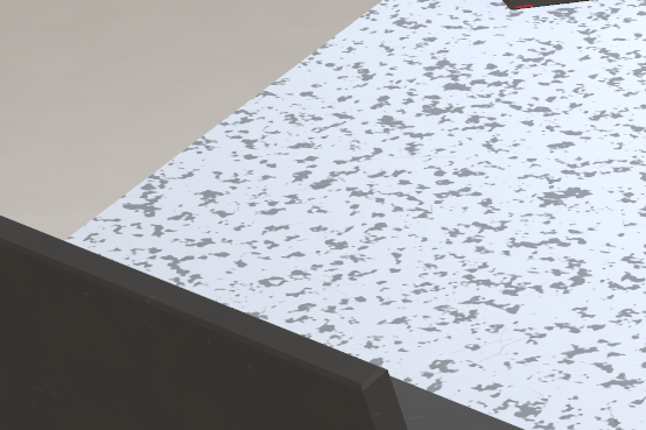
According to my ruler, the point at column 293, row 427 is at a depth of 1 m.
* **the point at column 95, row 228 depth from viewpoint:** 1.744 m
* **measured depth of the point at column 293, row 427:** 1 m
